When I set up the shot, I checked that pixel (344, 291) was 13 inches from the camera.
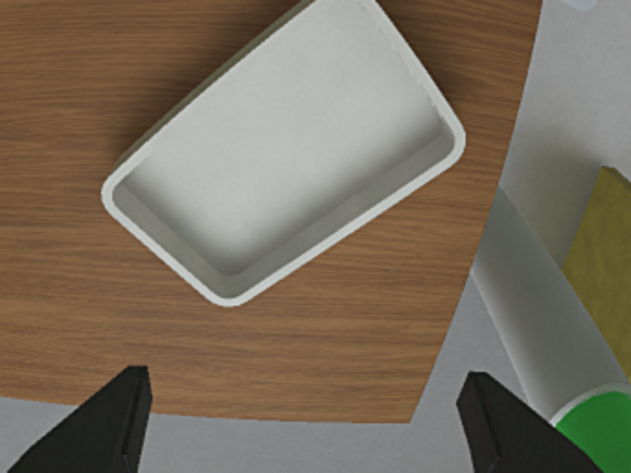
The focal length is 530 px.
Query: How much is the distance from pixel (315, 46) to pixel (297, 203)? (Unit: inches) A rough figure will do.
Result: 3
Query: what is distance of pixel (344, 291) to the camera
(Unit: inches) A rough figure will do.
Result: 13
